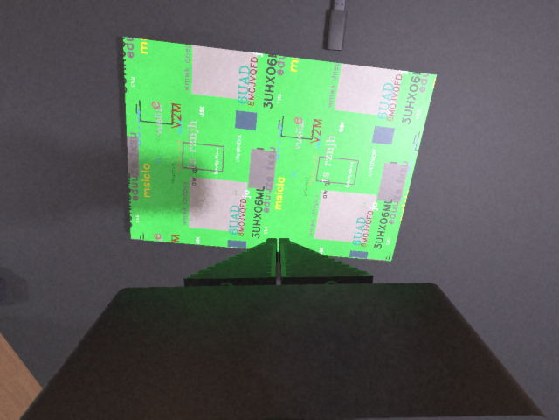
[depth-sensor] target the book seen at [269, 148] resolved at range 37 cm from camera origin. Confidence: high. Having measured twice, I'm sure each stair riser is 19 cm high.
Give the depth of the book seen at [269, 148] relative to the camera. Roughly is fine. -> 37 cm
